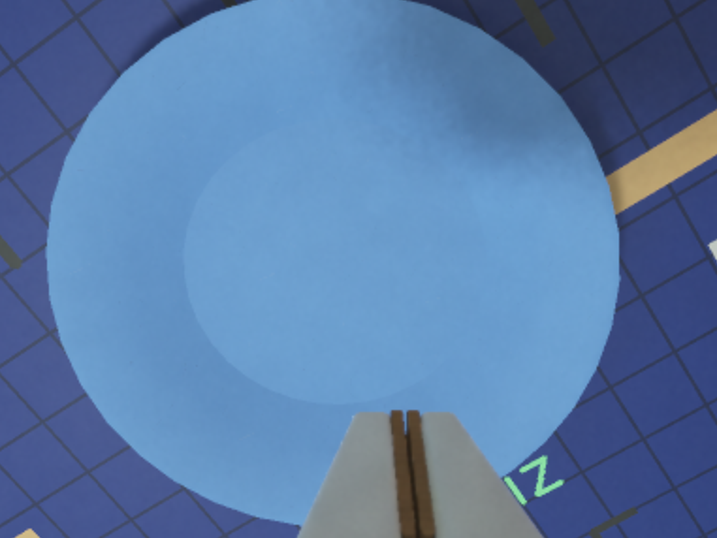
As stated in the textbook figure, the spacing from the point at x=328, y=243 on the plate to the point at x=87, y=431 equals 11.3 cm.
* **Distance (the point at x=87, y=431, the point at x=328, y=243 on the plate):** 11.3 cm
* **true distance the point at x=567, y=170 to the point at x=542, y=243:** 2.6 cm
